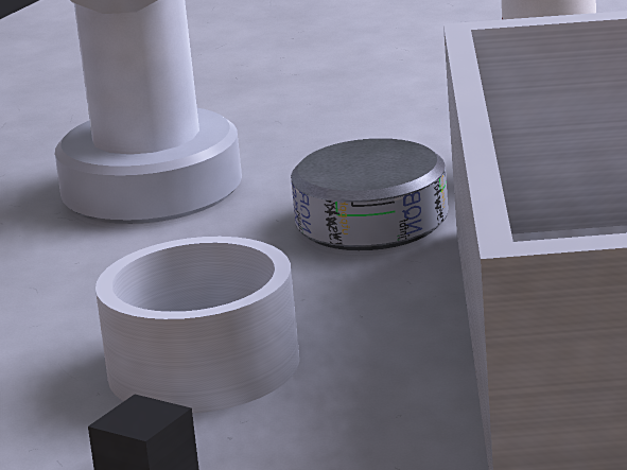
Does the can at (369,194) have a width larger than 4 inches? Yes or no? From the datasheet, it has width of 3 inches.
No.
